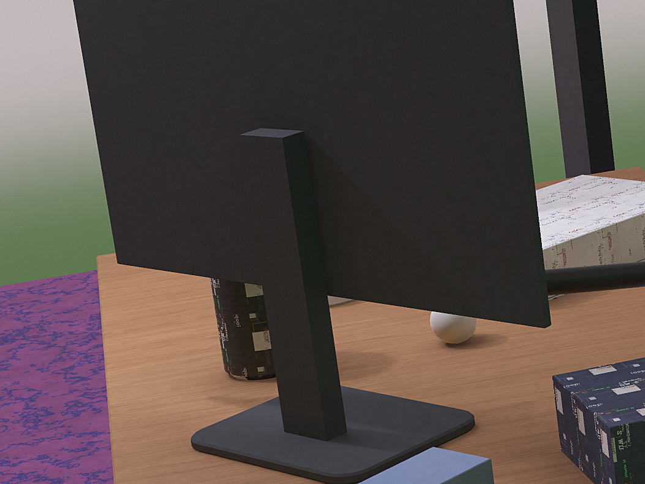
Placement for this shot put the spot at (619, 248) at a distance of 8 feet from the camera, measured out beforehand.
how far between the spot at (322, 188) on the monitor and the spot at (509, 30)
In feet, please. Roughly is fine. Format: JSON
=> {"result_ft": 1}
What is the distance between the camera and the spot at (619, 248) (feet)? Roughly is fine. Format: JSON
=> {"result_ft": 8}
